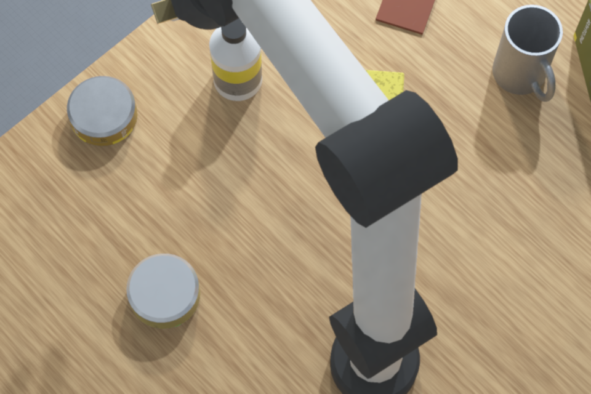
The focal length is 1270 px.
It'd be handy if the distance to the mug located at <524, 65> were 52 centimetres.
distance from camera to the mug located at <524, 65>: 155 centimetres
